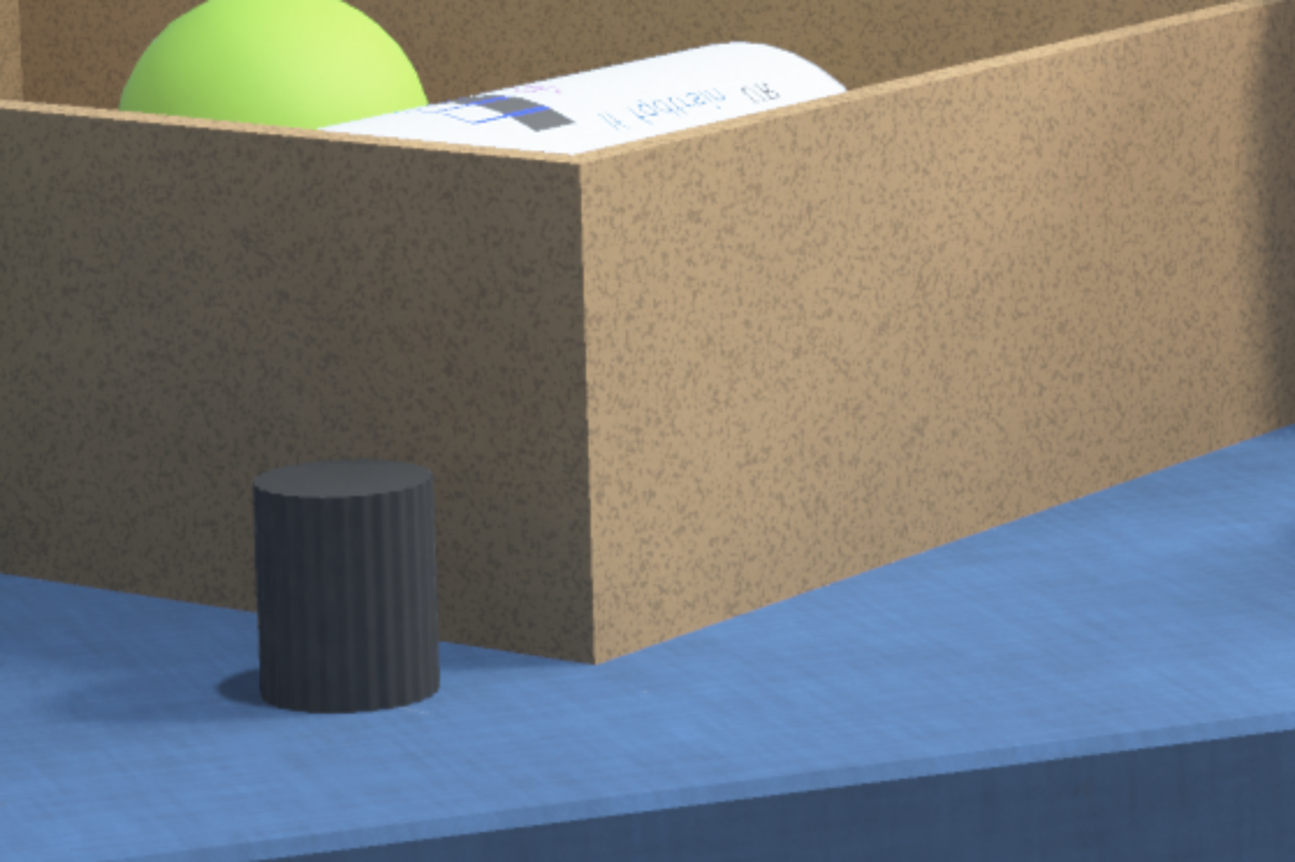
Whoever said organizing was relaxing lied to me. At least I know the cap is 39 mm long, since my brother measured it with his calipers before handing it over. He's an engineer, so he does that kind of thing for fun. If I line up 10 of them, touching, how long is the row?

390 mm

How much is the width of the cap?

approximately 27 mm

